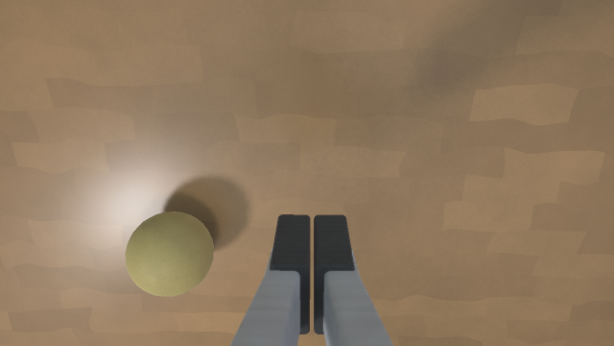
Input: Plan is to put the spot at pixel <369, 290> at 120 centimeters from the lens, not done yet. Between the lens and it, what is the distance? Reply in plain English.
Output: It's about 22.2 centimeters away.
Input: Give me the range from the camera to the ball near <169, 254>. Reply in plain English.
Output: It's 16.9 centimeters away.
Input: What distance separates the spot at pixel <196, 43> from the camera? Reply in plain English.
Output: It's about 17.4 centimeters away.
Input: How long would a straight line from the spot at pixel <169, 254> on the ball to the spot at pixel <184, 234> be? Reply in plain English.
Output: approx 1.1 centimeters
